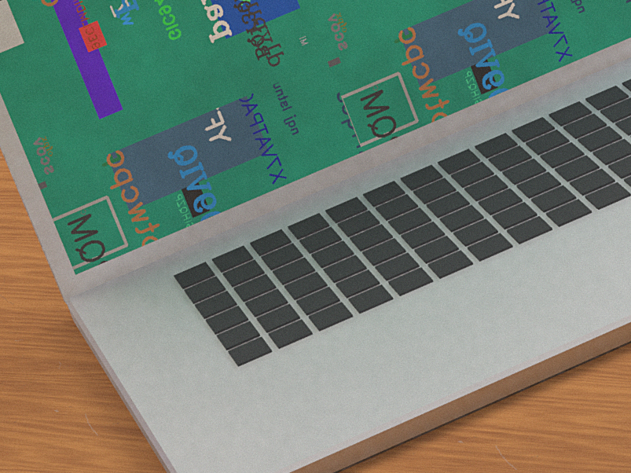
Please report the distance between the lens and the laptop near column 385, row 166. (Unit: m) 1.55 metres
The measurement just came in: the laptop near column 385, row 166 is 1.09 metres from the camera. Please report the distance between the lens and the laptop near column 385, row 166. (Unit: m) 1.09 metres
